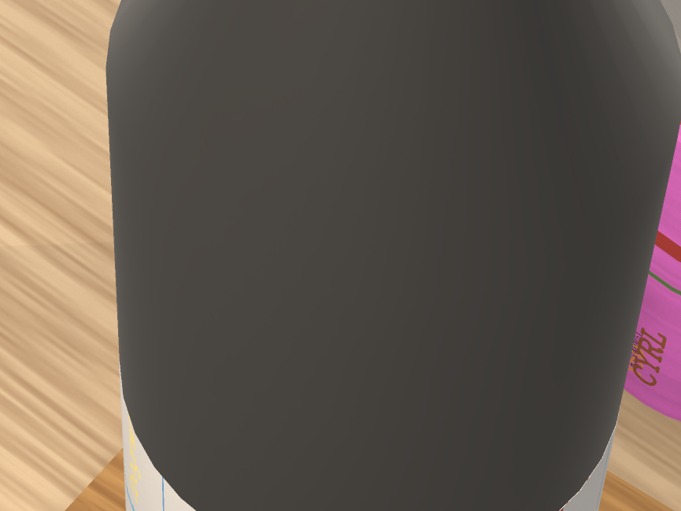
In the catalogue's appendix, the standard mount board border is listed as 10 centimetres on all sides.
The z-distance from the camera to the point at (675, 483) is 65 centimetres.
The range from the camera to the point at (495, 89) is 38 centimetres.
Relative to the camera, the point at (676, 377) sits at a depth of 64 centimetres.
